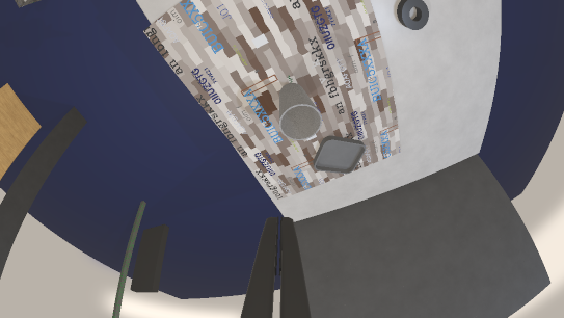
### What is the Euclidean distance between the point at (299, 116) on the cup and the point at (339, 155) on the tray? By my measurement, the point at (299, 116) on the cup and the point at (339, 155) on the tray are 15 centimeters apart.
15 centimeters.

